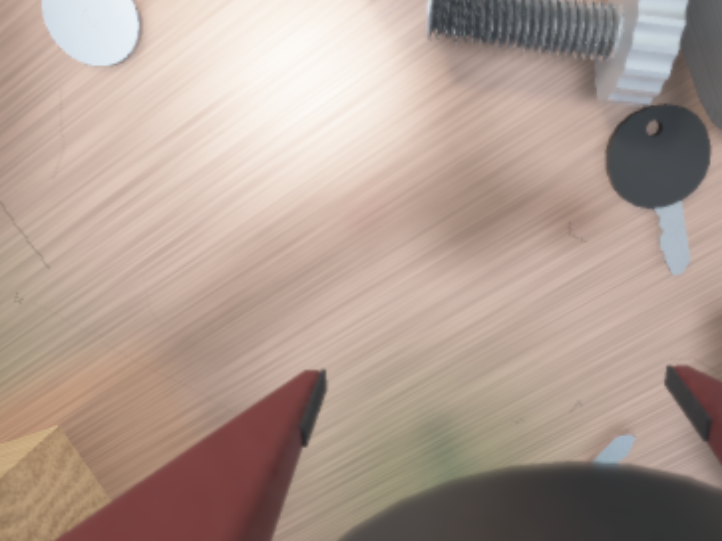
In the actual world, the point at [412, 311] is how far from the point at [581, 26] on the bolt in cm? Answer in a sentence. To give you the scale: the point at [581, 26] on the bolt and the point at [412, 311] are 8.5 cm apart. A string stretched from the point at [581, 26] on the bolt to the point at [412, 311] would measure 8.5 cm.
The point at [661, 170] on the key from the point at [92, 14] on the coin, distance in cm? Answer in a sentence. In the real scene, the point at [661, 170] on the key and the point at [92, 14] on the coin are separated by 14.4 cm, point to point.
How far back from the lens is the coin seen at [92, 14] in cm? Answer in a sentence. The distance from the camera to the coin seen at [92, 14] is 14.7 cm.
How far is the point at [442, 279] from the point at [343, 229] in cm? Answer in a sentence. The distance from the point at [442, 279] to the point at [343, 229] is 3.1 cm.
